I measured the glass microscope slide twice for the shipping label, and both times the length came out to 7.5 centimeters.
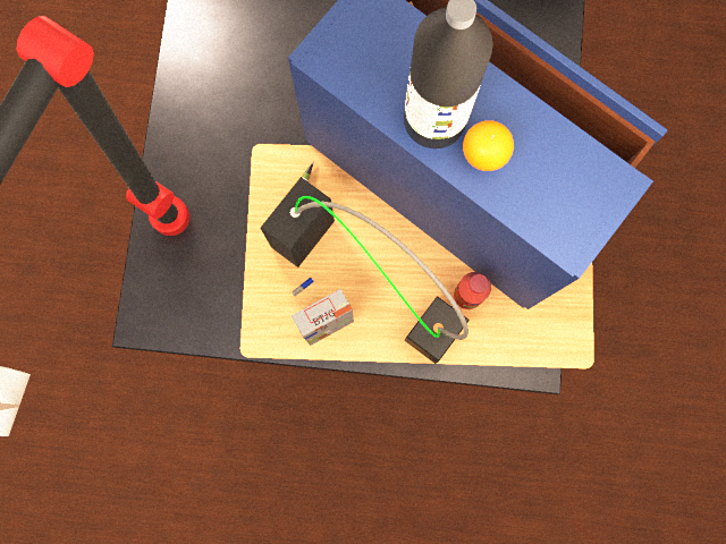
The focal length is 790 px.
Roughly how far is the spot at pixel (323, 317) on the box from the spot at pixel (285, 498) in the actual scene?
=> 109.1 centimeters
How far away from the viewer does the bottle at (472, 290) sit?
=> 128.7 centimeters
